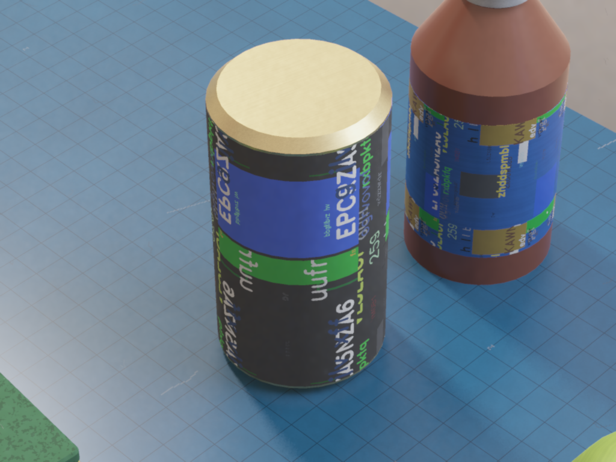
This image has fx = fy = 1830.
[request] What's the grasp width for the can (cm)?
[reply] About 6.5 cm.
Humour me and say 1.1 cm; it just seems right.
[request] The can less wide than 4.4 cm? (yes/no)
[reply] No.
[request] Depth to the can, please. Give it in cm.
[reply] About 63.9 cm.
